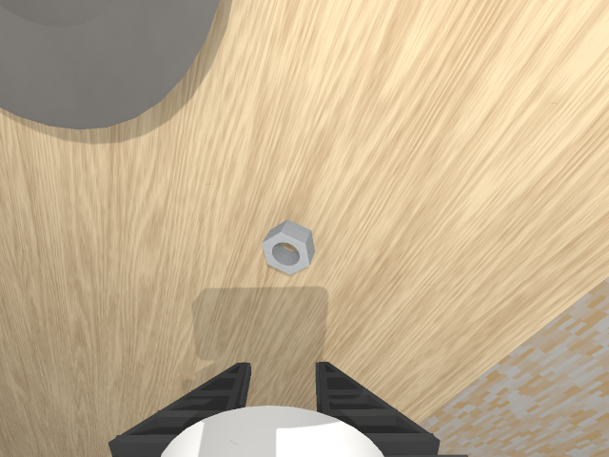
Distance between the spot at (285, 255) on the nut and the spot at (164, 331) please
approx. 19.3 centimetres
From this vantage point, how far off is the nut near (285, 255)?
approx. 26.4 centimetres
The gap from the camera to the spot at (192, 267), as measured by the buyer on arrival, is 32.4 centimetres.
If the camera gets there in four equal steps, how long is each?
8.1 centimetres
